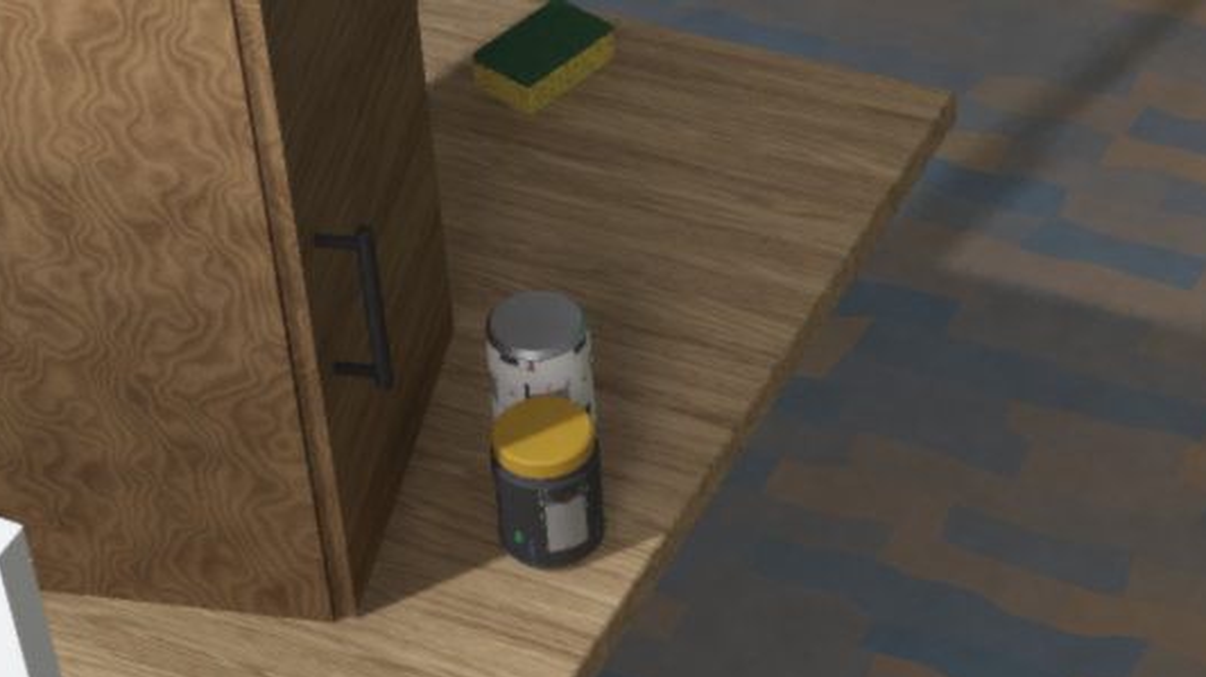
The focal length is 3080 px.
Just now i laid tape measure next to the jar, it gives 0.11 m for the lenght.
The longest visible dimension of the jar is 0.11 m.
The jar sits 1.94 m from the camera.
